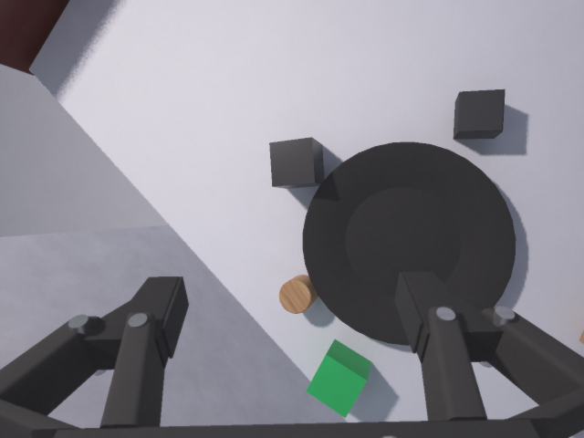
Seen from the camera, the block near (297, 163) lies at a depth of 34 cm.
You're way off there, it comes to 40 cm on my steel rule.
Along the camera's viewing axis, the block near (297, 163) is 40 cm out.
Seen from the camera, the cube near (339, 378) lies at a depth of 39.2 cm.
